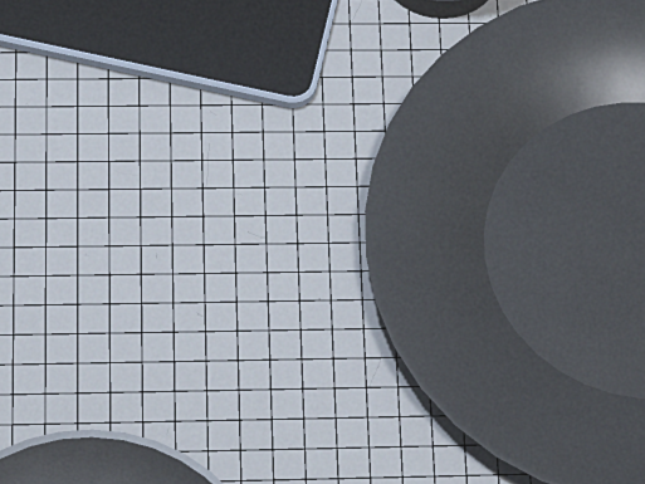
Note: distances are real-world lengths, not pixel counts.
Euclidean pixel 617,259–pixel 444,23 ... 12.9 cm.
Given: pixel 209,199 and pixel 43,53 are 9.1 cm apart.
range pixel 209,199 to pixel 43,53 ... 9.1 cm.
